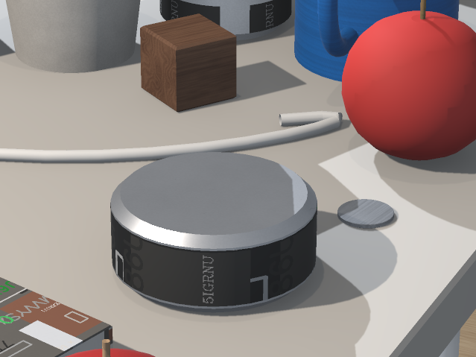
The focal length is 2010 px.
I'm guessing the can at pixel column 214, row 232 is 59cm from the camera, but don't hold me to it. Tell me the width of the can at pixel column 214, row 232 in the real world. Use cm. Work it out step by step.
Depth ≈ 81.7 cm
Edges: (111, 232), (316, 232)
Span in the image = 316 − 111 = 205 px
True span = depth × span in the image / focal length = 81.7 × 205 / 2010 = 8.3 cm
